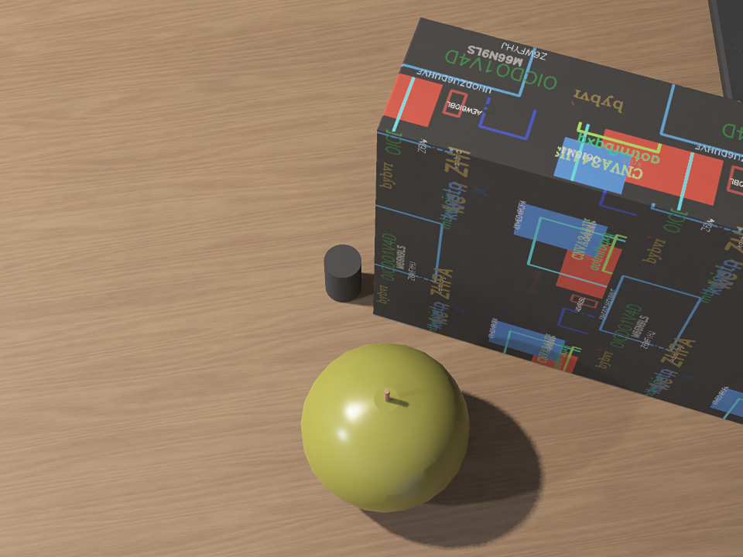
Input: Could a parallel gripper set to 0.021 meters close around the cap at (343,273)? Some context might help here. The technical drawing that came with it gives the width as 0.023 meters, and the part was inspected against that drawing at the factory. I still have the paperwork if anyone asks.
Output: Nope
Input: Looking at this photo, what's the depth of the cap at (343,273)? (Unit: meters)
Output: 0.771
